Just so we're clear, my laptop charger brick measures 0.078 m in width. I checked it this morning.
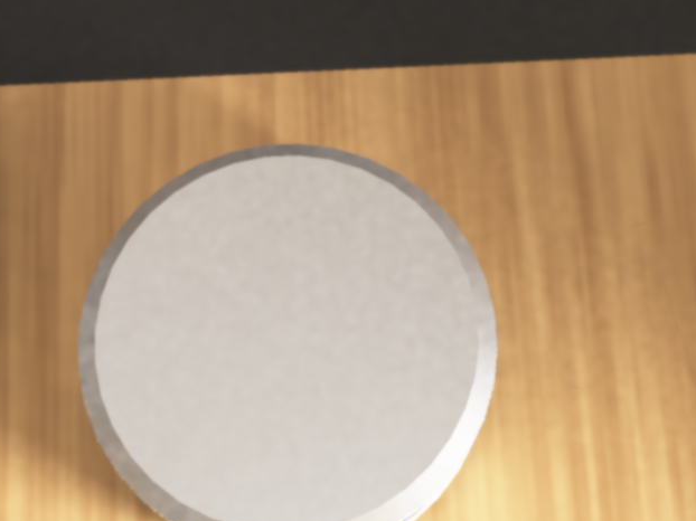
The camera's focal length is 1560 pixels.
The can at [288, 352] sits 0.314 m from the camera.
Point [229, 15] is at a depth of 0.371 m.
